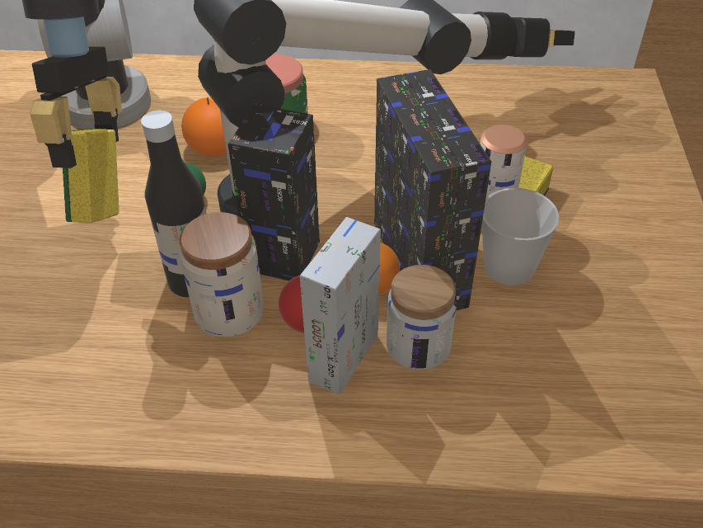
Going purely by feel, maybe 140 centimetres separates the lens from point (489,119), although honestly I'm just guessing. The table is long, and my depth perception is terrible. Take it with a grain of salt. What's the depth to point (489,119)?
115 centimetres.
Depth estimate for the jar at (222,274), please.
80 centimetres.
